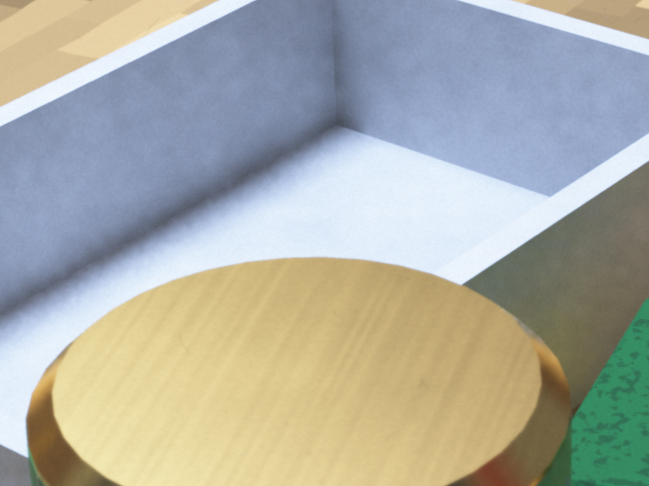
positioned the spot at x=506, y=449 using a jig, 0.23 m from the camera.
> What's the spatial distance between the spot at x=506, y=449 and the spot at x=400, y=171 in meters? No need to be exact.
0.22
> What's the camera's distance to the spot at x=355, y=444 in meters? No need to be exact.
0.23
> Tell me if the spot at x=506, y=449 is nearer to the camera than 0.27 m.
Yes.
